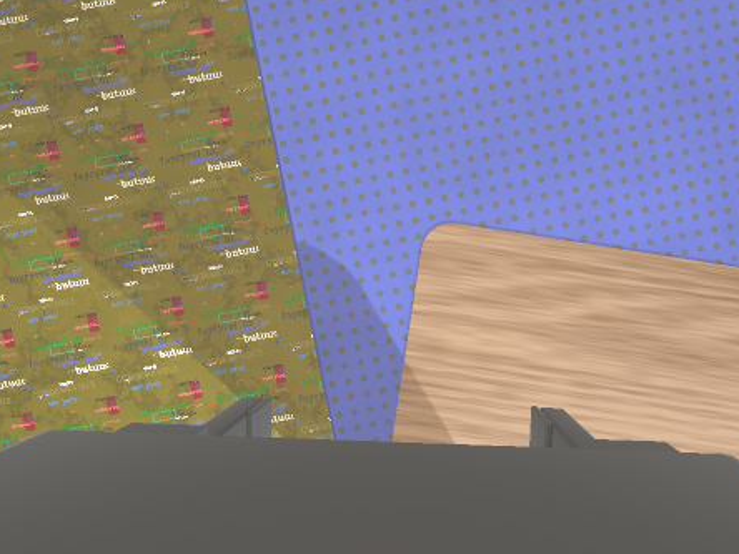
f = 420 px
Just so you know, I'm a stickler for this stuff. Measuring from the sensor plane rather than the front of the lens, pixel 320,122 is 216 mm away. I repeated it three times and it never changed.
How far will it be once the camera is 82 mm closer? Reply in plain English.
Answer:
That would be 134 mm.
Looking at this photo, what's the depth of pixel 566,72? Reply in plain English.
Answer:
Pixel 566,72 is at a depth of 205 mm.
